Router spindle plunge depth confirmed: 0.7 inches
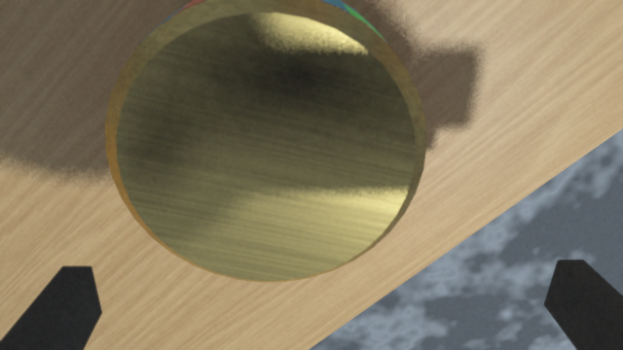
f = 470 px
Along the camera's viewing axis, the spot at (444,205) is 6.8 inches out.
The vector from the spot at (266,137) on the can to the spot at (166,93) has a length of 1 inch.
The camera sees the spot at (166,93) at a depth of 4.4 inches.
